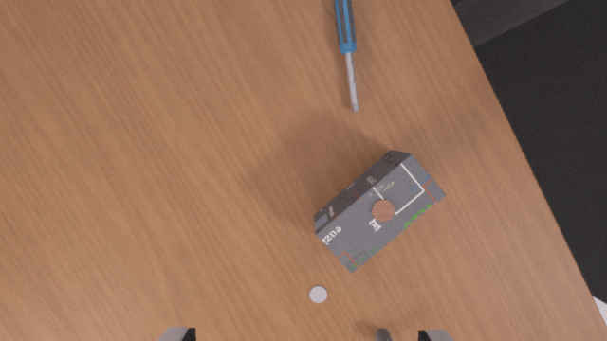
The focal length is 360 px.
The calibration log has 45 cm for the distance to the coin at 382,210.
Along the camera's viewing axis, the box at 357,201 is 45.1 cm out.
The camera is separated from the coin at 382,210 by 45 cm.
